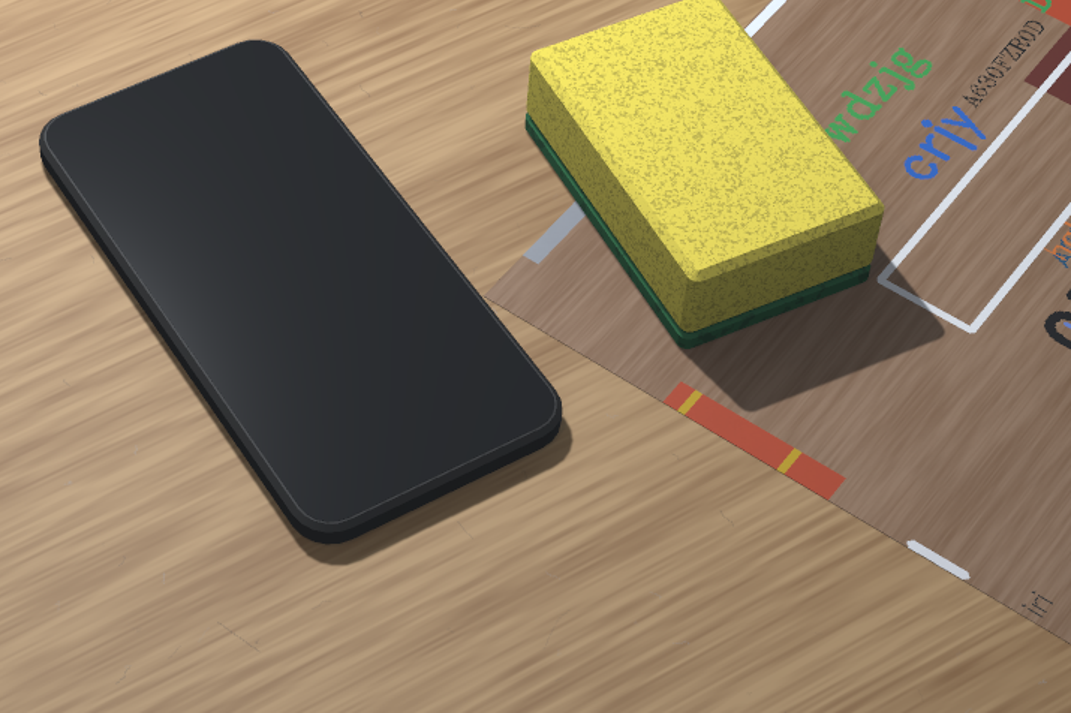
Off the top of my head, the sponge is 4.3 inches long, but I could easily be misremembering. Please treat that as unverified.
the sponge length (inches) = 3.6
